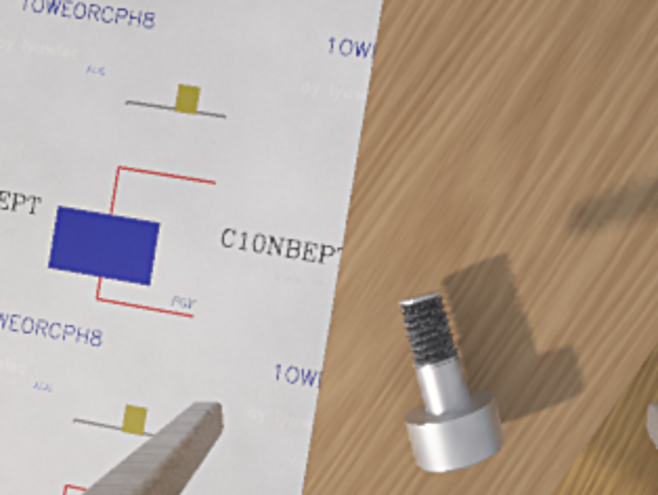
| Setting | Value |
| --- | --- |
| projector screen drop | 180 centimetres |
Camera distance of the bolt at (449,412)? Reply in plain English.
Measured from the camera, the bolt at (449,412) is 16.2 centimetres away.
